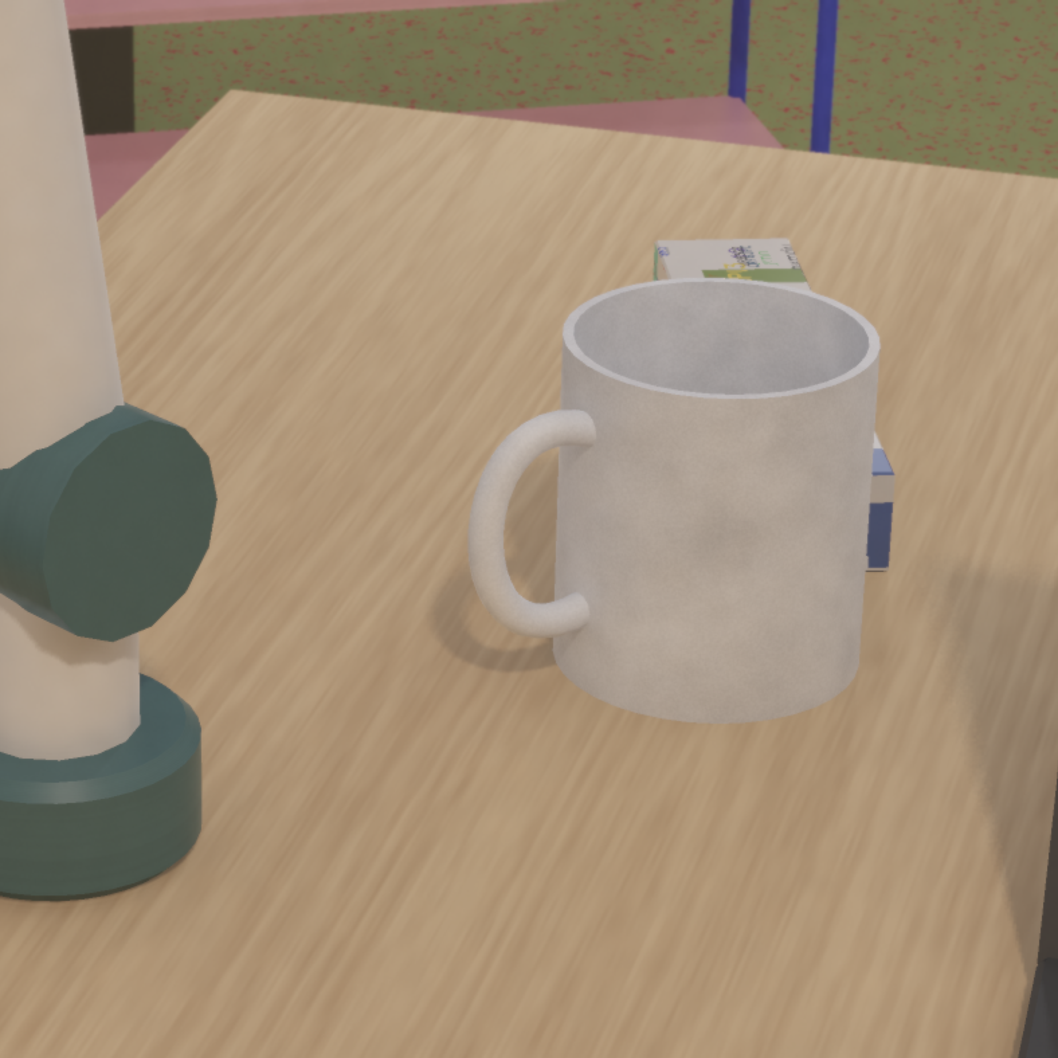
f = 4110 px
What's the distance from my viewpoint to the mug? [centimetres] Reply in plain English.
The camera depth at the mug is 112.9 centimetres.
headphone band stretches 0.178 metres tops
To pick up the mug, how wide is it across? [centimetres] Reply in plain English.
Measured across, the mug comes to 11.2 centimetres.
